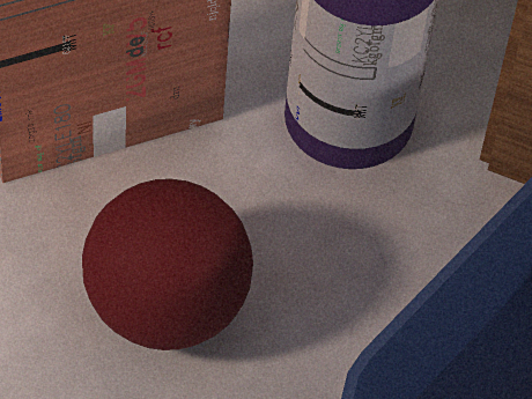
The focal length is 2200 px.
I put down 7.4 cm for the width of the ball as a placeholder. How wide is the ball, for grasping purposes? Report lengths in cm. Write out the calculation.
Depth ≈ 84.6 cm
Endpoints: (82, 264), (252, 264)
Apparent span = 252 − 82 = 170 px
Actual span = depth × apparent span ÷ focal length = 84.6 × 170 ÷ 2200 = 6.5 cm
